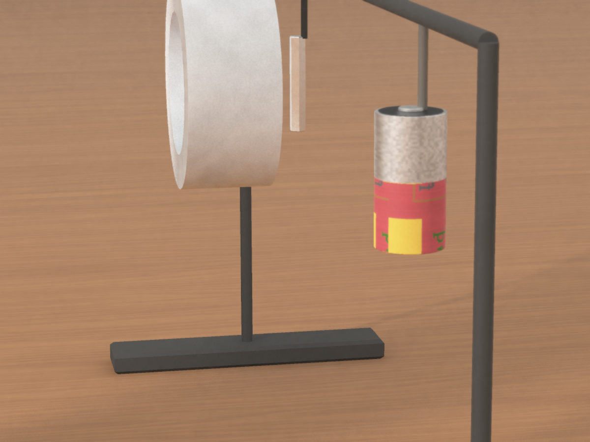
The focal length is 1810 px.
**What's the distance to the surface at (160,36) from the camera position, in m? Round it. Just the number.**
2.7

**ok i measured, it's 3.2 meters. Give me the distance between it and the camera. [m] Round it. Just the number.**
3.2

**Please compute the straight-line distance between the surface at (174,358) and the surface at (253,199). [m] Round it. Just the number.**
0.58

